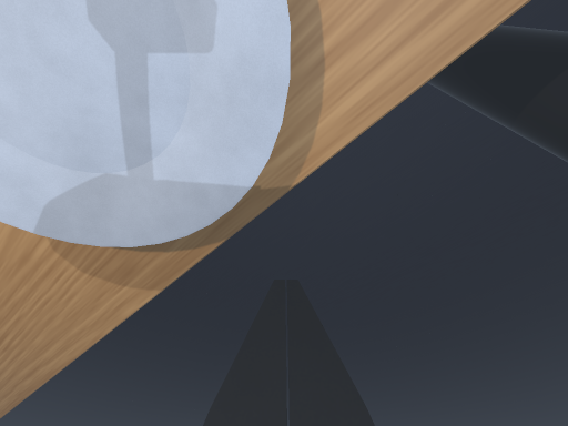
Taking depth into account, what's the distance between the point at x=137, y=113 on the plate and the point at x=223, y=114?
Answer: 5.4 centimetres
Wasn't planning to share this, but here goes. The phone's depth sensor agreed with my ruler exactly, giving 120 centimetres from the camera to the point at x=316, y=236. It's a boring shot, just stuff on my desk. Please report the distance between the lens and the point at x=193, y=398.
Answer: 222.1 centimetres
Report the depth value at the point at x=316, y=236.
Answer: 120 centimetres
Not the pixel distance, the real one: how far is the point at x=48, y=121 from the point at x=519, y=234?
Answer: 152.1 centimetres
